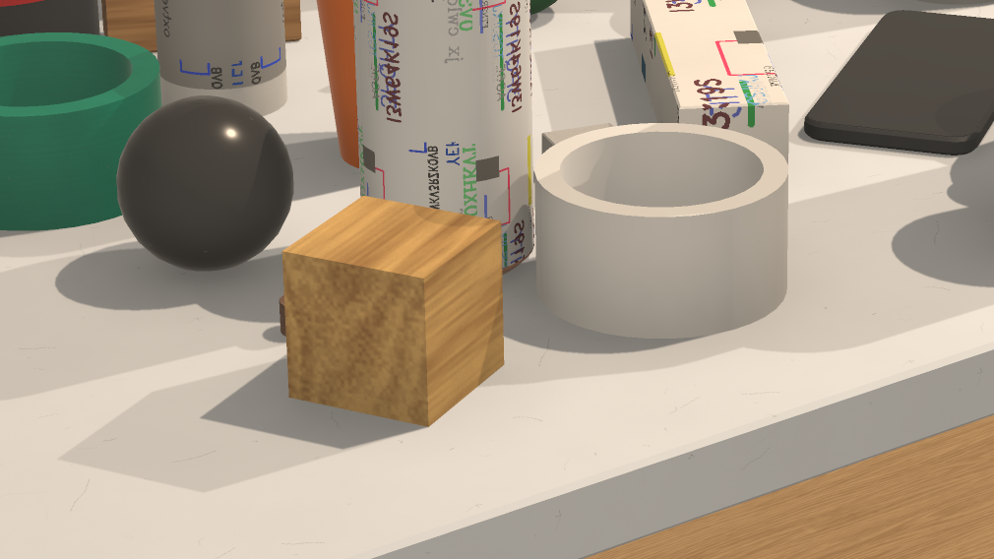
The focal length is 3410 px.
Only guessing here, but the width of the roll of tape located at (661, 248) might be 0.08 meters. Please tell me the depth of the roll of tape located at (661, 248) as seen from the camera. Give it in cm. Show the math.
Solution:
True size ≈ 9.2 cm
Edges: (535, 230), (786, 230)
Size in pixels = 786 - 535 = 251 px
Depth = focal length · true size / size in pixels = 3410 · 9.2 / 251 = 125.0 cm
